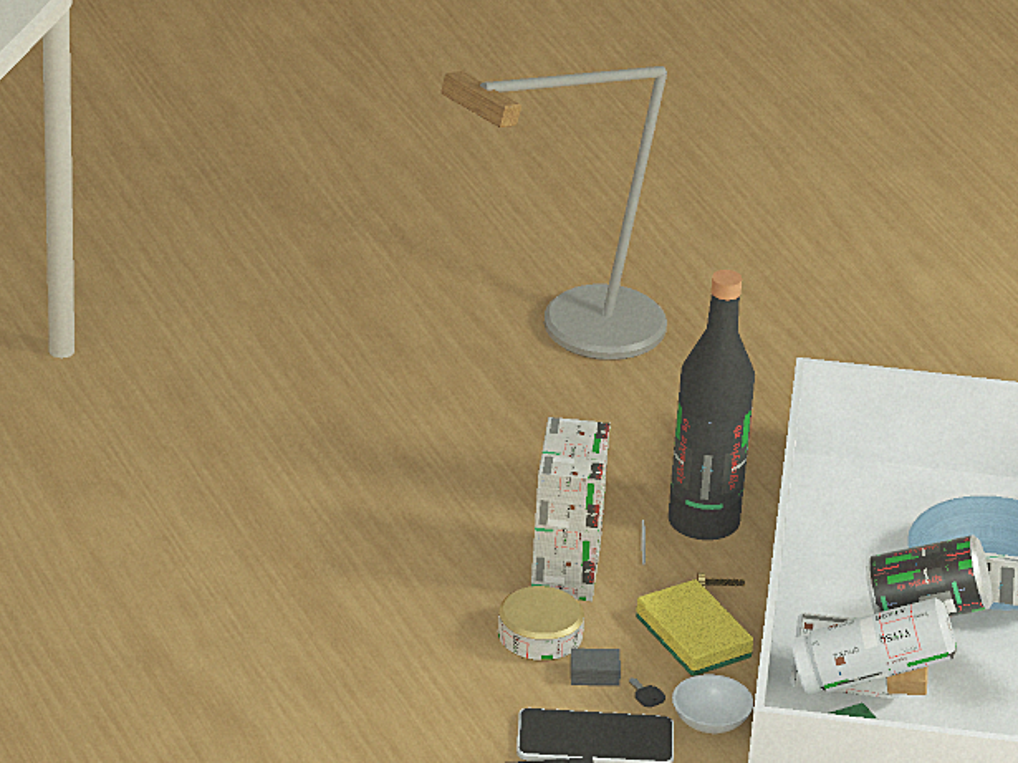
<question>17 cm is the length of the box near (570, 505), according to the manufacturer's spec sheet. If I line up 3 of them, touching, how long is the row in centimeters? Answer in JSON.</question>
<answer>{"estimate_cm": 51}</answer>
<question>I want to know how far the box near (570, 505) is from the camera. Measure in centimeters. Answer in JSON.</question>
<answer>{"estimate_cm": 383}</answer>
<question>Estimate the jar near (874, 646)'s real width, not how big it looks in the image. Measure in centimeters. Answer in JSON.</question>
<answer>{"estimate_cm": 6}</answer>
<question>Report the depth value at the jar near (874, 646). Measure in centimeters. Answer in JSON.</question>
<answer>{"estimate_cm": 367}</answer>
